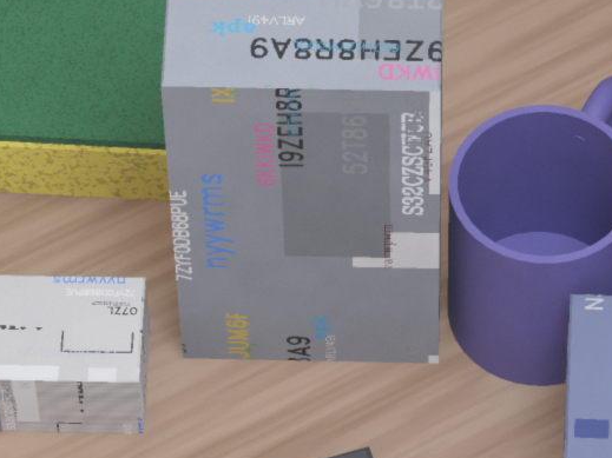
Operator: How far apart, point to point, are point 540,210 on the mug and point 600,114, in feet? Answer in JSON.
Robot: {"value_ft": 0.2}
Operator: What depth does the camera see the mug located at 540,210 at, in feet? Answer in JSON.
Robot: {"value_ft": 5.3}
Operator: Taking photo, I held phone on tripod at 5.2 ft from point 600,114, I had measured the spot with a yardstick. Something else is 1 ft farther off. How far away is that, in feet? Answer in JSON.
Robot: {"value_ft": 6.2}
